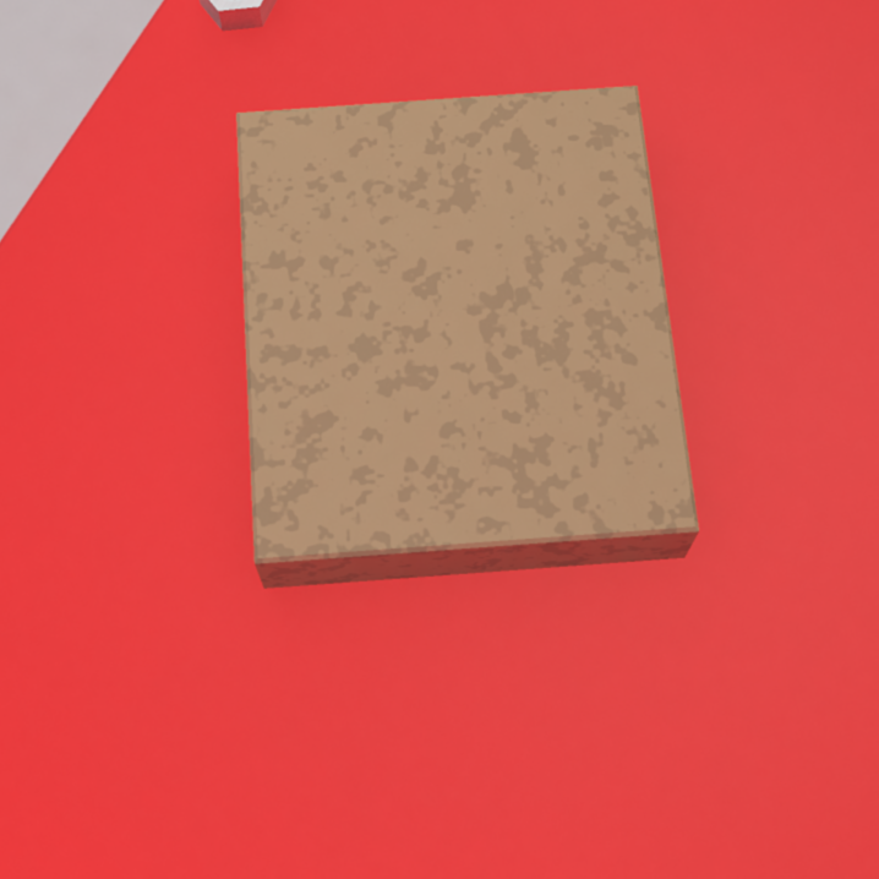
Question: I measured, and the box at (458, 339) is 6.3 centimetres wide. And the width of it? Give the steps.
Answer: Actual size = 6.3 cm (from the question)
Answer: 6.3 cm
